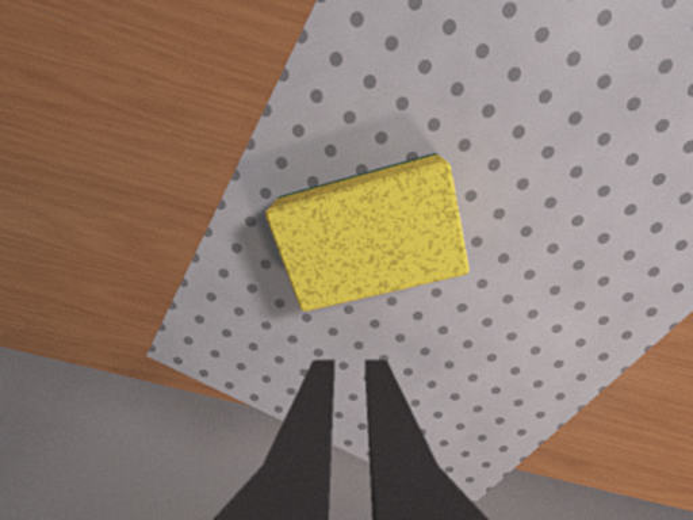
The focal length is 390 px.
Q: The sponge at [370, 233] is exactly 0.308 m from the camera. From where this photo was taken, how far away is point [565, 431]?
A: 0.44 m
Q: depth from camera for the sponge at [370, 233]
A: 0.308 m
